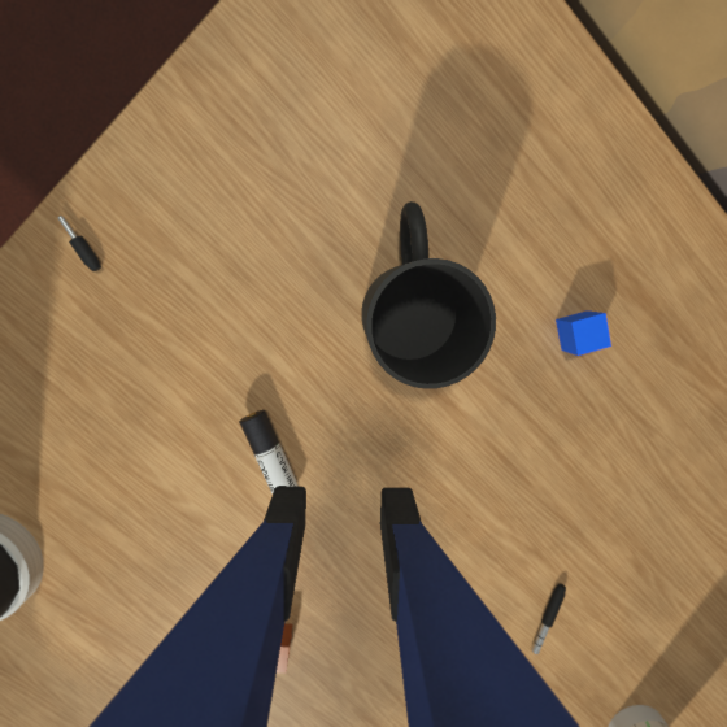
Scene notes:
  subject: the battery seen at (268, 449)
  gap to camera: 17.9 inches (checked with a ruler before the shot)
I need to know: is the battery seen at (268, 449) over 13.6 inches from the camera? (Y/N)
Y.
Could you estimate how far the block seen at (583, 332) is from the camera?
17.2 inches.
